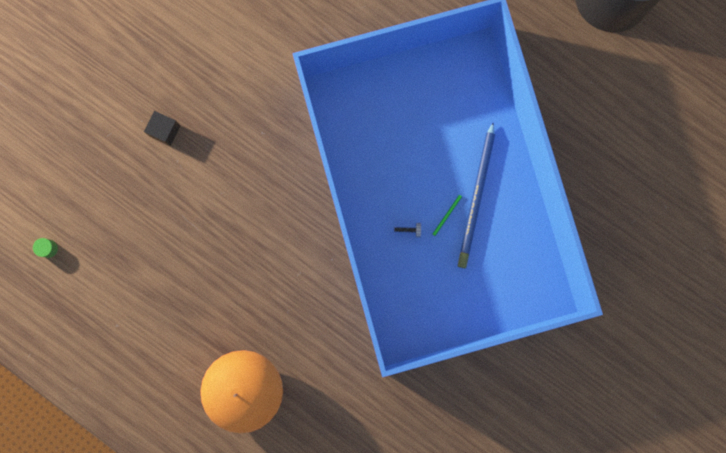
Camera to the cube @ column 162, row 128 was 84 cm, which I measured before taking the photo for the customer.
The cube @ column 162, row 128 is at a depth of 84 cm.
